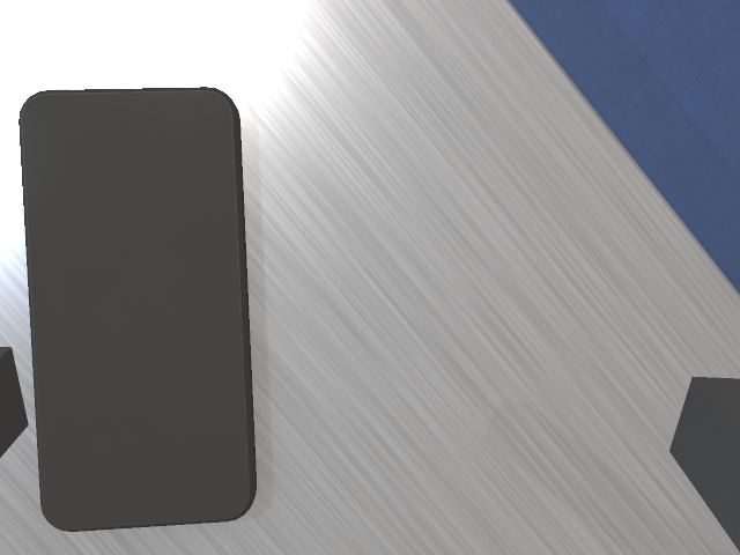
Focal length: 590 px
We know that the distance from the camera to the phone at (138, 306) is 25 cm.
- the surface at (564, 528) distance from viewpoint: 28 cm.
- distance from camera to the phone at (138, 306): 25 cm.
